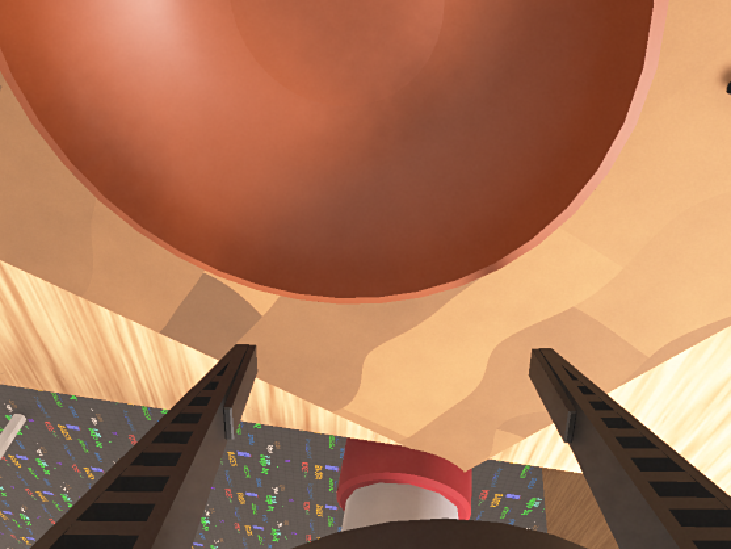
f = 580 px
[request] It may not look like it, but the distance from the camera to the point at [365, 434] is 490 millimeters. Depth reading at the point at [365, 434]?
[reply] 490 millimeters
